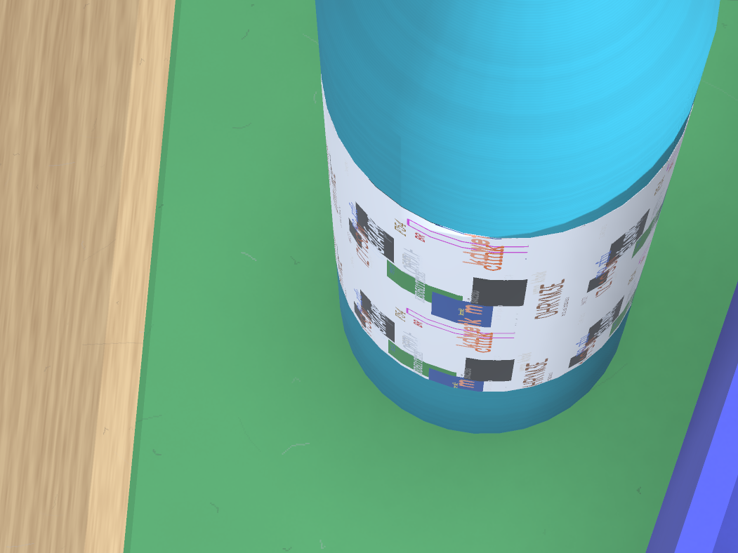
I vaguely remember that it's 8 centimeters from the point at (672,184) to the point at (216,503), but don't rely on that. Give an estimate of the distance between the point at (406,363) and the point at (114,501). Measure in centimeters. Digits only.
73
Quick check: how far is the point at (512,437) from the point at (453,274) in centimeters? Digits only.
12
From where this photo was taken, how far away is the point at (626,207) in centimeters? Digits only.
46
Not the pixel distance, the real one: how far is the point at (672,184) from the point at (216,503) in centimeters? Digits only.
15
